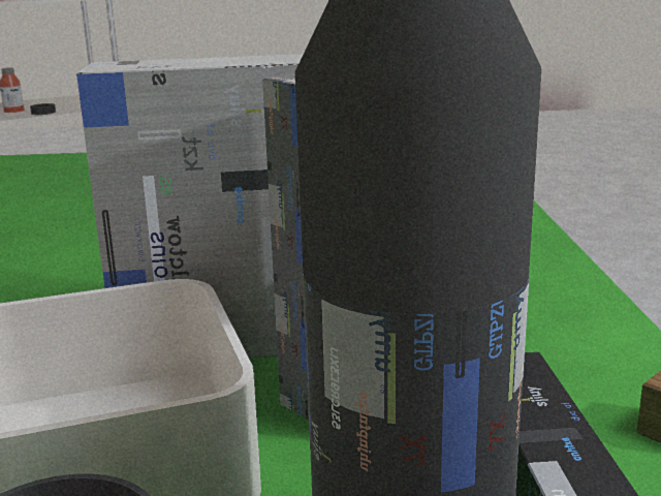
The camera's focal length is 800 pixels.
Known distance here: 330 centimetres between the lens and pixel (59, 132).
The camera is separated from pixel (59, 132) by 330 centimetres.
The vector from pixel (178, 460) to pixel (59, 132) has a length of 324.4 centimetres.
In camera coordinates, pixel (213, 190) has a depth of 38.8 centimetres.
